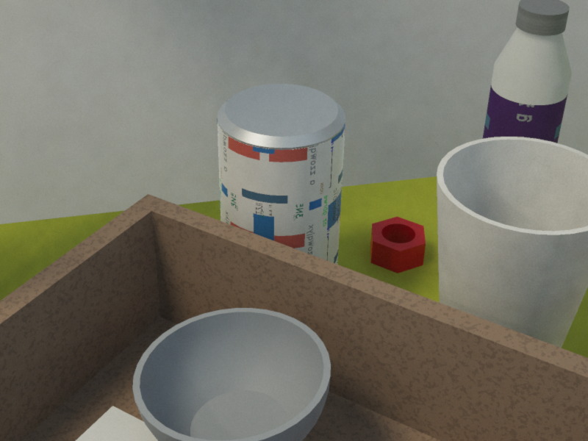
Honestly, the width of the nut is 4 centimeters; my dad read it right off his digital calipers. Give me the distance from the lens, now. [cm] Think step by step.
Real size = 4.0 cm (your figure)
Edges: (370, 244), (425, 244)
Size in pixels = 425 - 370 = 55 px
Focal length ≈ 910 px
Depth = focal length · real size / size in pixels = 910 · 4.0 / 55 = 66.2 cm
